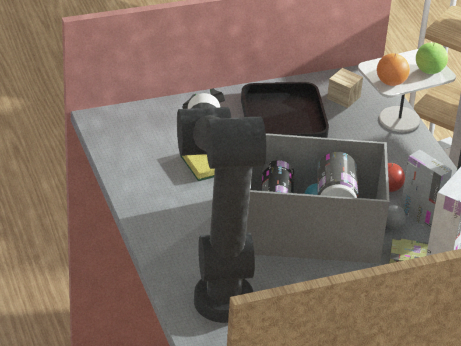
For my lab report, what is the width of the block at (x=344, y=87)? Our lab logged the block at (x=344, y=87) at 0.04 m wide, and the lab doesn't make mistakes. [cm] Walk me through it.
Real span ~ 4.0 cm (given)
Answer: 4.0 cm
